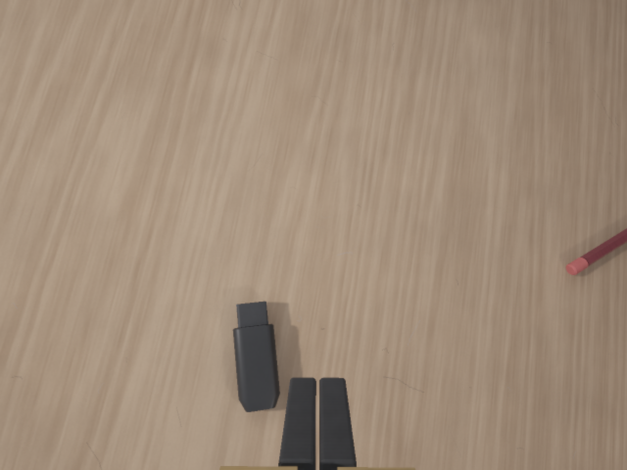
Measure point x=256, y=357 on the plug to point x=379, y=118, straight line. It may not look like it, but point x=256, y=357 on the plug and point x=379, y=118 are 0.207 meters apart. 0.207 meters
